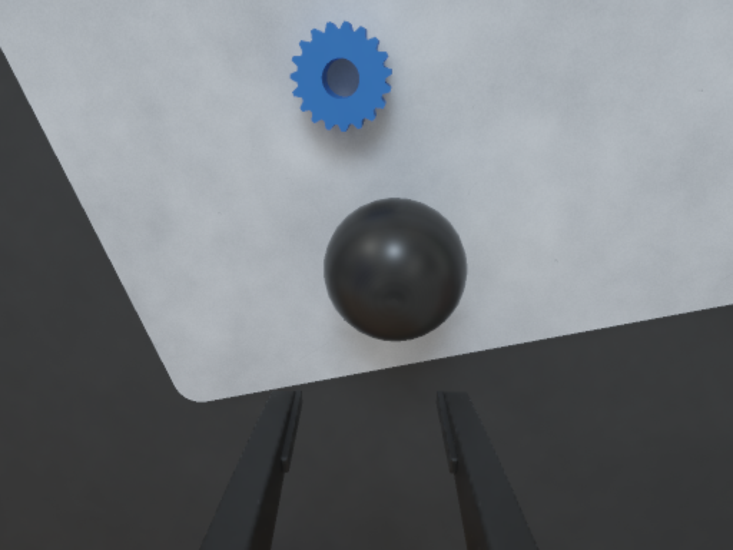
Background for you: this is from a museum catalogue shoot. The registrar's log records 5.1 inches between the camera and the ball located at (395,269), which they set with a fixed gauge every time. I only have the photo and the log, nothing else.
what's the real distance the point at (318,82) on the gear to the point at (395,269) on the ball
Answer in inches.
About 2.4 inches
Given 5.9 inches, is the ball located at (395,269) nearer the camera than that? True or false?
True
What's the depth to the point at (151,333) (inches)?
About 7.7 inches
